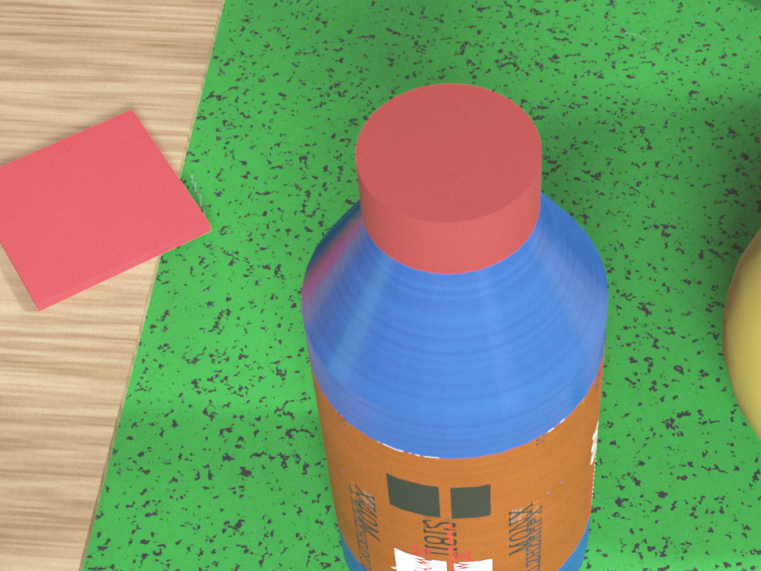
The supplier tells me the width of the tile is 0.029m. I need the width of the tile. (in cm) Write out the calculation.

True span = 2.9 cm (from the question)
No estimate is needed, so the answer is 2.9 cm.
